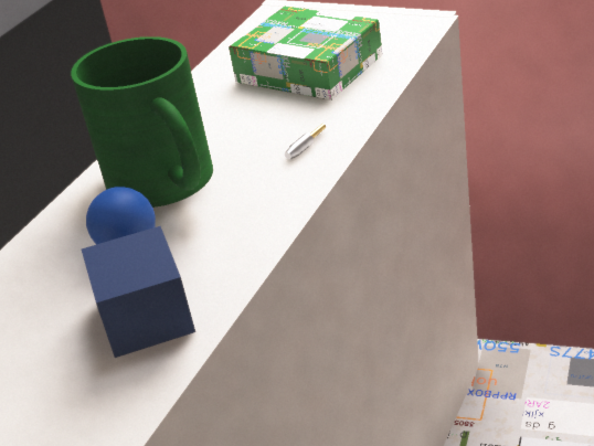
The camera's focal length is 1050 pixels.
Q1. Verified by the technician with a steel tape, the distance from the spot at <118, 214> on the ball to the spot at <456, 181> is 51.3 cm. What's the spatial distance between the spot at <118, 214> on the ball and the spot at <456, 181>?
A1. 51.3 cm

